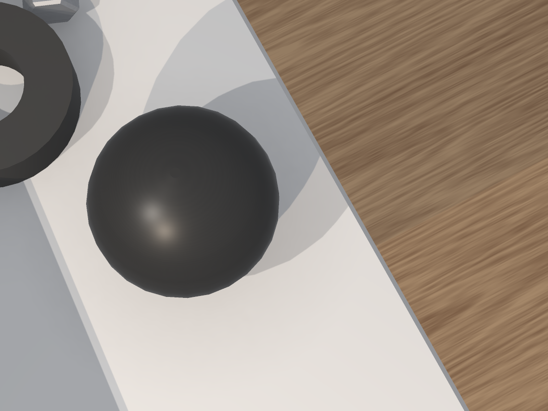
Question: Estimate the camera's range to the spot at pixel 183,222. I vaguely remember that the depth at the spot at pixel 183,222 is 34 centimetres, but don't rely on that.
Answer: Around 40.4 centimetres.

